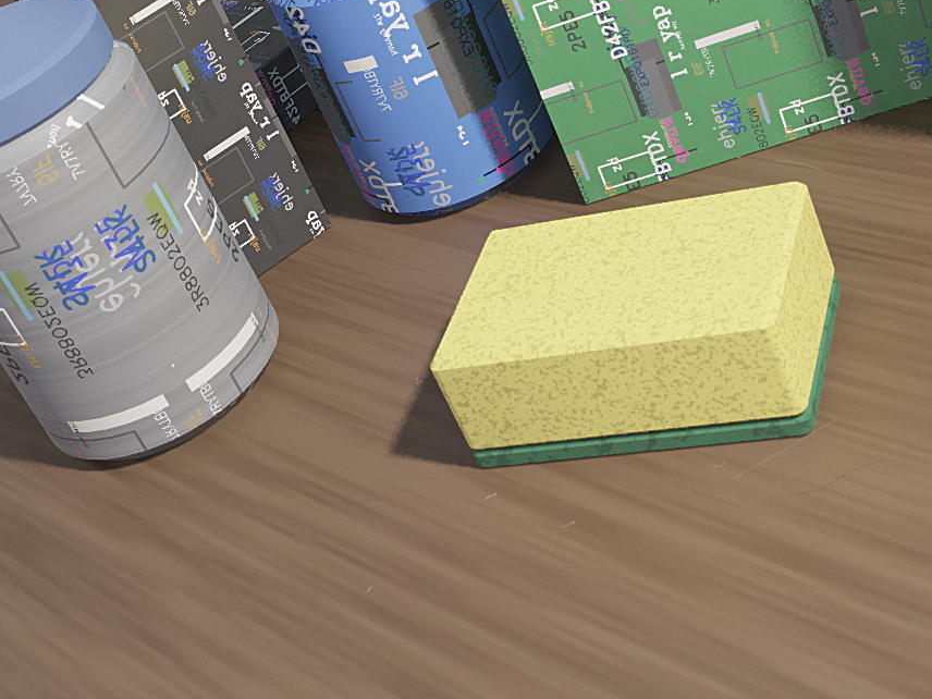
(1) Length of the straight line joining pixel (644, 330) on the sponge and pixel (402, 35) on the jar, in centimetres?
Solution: 17 cm
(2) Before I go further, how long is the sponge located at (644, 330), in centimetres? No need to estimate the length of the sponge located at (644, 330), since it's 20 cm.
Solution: 20 cm
